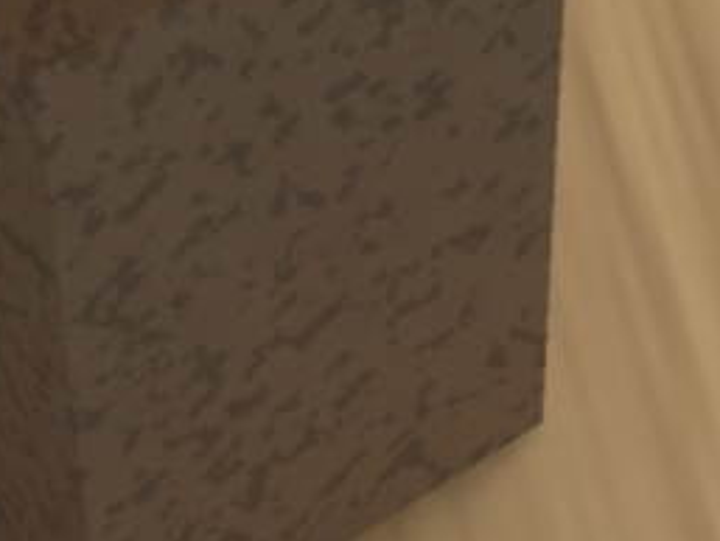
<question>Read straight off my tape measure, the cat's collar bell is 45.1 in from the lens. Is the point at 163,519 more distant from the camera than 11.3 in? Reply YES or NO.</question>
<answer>YES.</answer>
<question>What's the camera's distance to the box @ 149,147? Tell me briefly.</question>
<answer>12.8 in or so.</answer>
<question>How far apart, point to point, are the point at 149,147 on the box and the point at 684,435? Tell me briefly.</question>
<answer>Straight line: 4 in.</answer>
